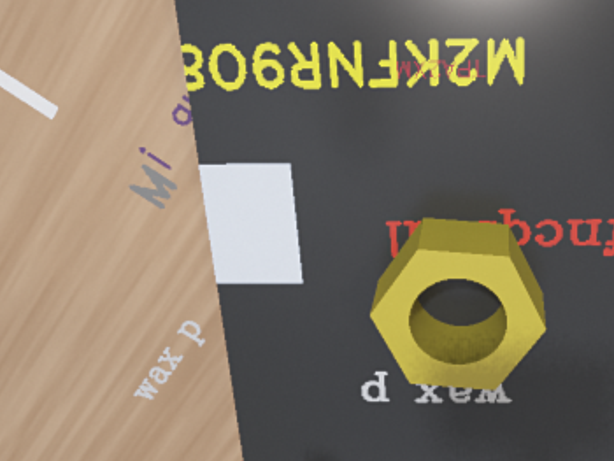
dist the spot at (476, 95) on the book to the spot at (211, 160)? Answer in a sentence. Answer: A string stretched from the spot at (476, 95) on the book to the spot at (211, 160) would measure 7 cm.
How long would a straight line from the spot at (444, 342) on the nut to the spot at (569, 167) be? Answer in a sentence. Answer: Going straight from the spot at (444, 342) on the nut to the spot at (569, 167) covers 5.6 cm.
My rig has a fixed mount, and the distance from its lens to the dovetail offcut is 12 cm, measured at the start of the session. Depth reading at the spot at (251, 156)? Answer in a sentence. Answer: The z-distance from the camera to the spot at (251, 156) is 25.1 cm.
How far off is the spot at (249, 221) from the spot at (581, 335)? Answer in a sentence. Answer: Between the spot at (581, 335) and the spot at (249, 221), the distance is 9.5 cm.
